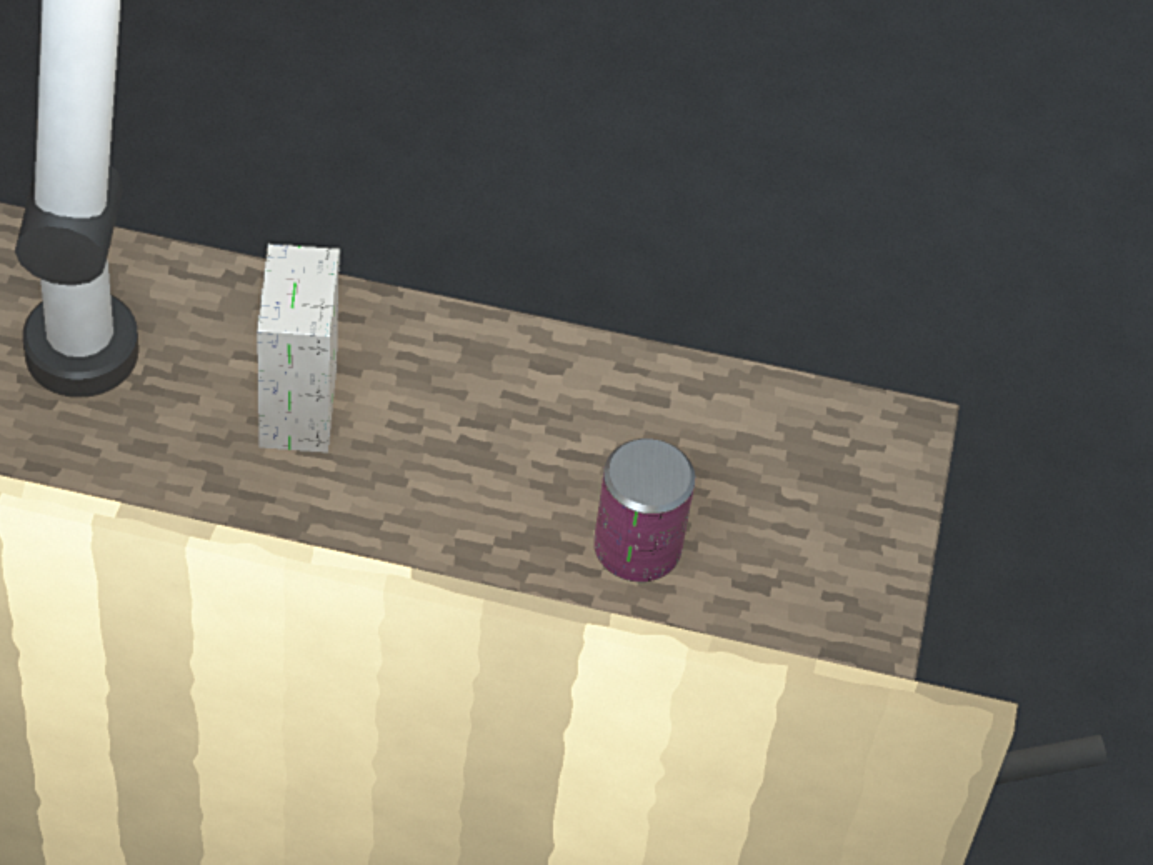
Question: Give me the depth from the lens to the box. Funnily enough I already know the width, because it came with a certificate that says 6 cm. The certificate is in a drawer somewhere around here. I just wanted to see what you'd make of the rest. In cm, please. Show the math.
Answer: Real span = 6.0 cm, as given
Edge pixels: (258, 347), (335, 349)
Apparent span = √((335 − 258)² + (349 − 347)²) = 77 px
Focal length ≈ 2930 px
Distance from the camera = focal length × real span ÷ apparent span = 2930 × 6.0 ÷ 77 = 228.3 cm
